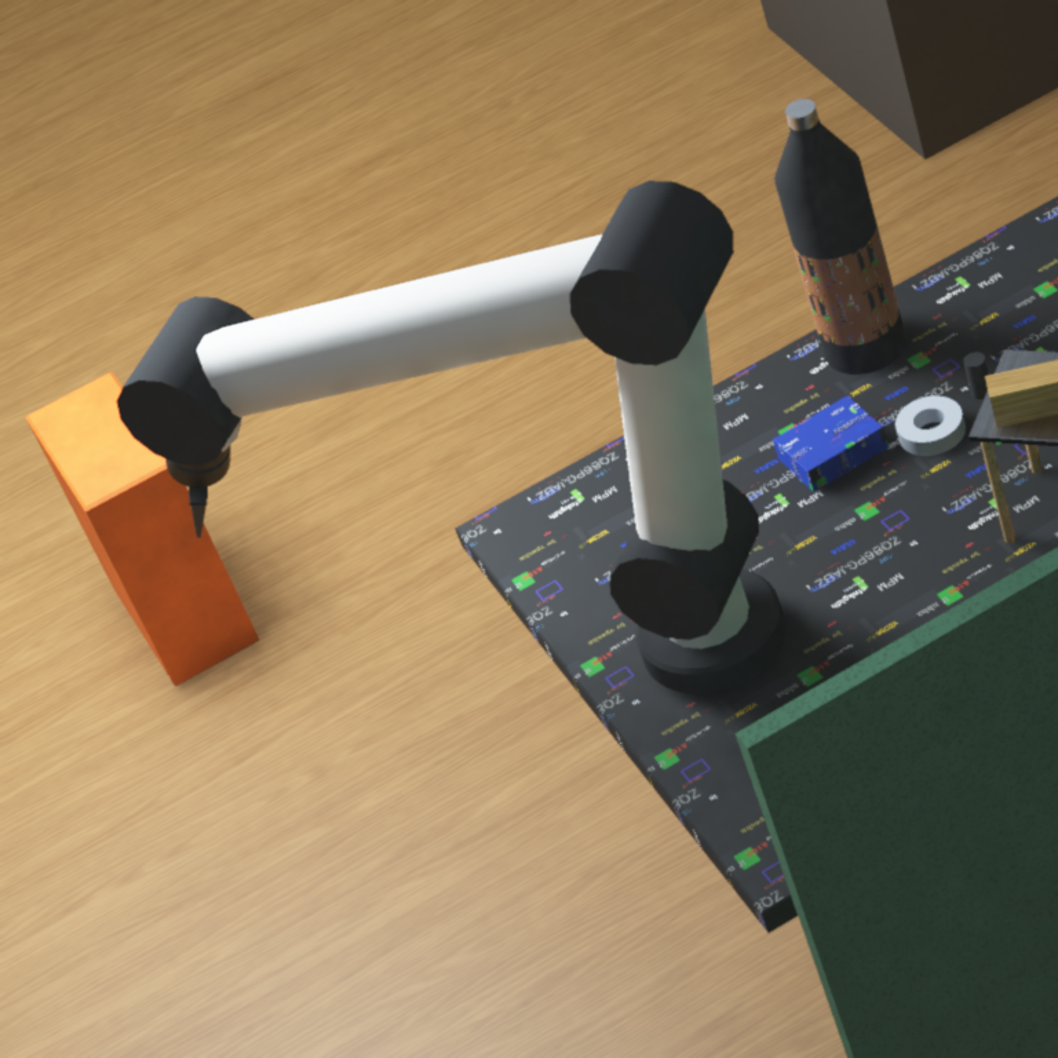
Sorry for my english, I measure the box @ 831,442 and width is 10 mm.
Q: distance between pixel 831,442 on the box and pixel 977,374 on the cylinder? 16 centimeters
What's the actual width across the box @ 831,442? 10 mm can't be right. It looks like about 10 centimeters.
